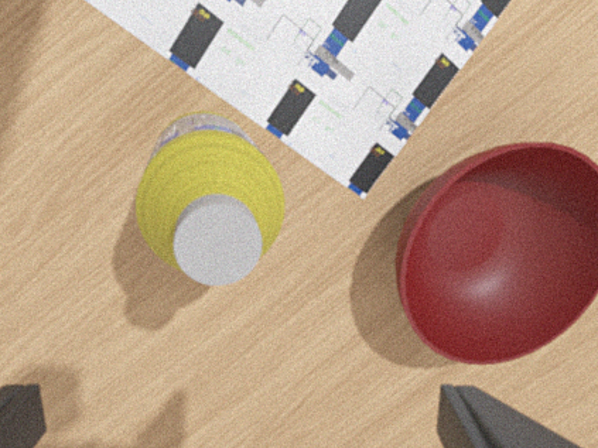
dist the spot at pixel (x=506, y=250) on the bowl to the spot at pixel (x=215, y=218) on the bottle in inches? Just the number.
10.9

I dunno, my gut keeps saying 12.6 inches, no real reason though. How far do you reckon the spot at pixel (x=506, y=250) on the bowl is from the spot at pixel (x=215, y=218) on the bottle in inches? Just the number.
10.9

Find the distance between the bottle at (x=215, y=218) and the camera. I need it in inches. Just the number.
6.2

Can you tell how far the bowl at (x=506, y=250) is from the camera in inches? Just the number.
14.2

